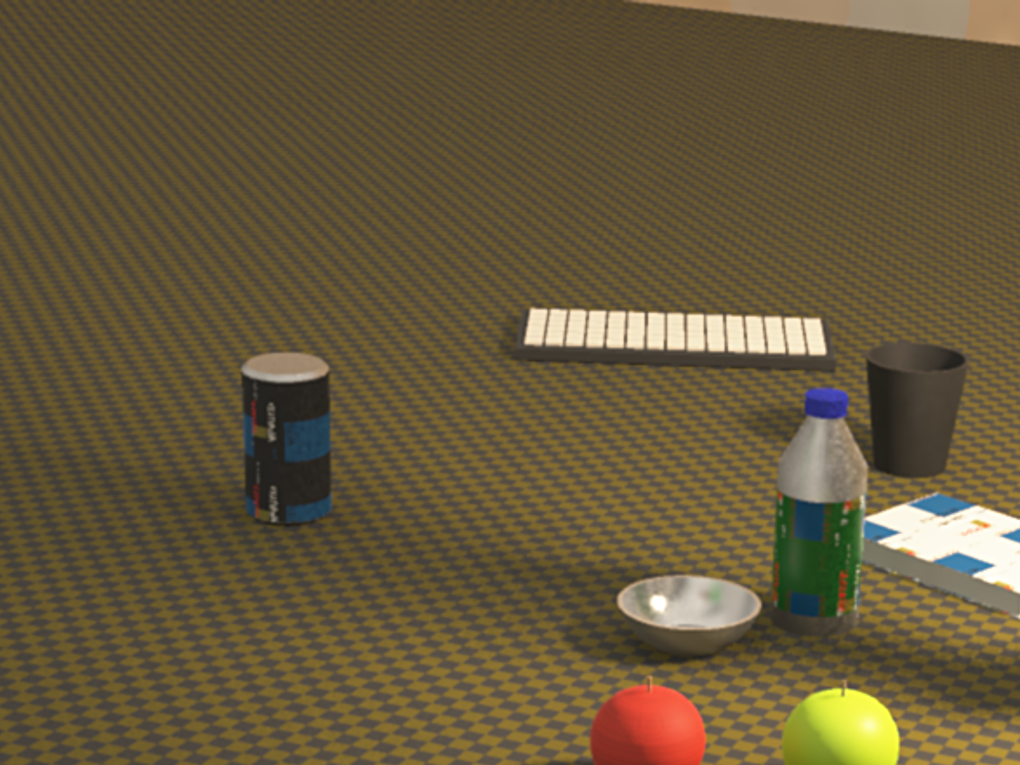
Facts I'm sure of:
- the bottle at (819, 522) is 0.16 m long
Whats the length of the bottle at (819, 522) 0.16 m
